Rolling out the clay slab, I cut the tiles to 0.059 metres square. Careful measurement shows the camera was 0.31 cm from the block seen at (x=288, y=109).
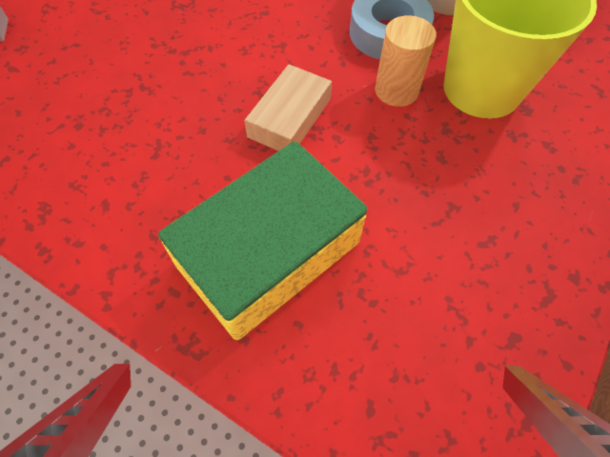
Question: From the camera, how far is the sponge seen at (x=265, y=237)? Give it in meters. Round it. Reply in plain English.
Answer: It's 0.24 metres away.

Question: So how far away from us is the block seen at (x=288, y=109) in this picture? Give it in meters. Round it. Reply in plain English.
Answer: About 0.31 metres, going by the photo. Is 0.31 cm a typo?

